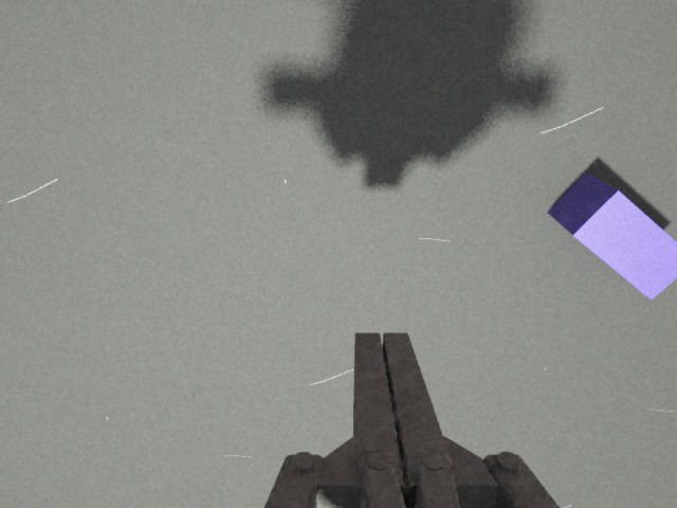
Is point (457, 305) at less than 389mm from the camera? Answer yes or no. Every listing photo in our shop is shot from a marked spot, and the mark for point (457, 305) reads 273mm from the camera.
yes
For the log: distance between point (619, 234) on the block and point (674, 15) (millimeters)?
Straight line: 94mm.
